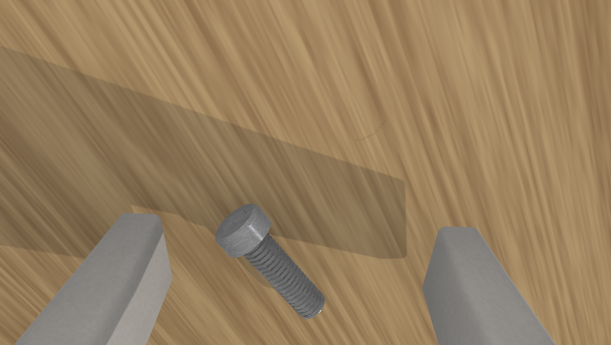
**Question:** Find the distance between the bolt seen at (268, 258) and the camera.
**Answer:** Roughly 9.2 centimeters.

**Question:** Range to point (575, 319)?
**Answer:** Estimated at 11.9 centimeters.

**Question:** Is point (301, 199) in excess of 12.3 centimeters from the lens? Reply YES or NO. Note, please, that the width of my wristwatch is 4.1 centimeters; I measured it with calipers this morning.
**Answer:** NO

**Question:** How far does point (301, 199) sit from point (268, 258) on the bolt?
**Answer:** Somewhere around 1.6 centimeters.

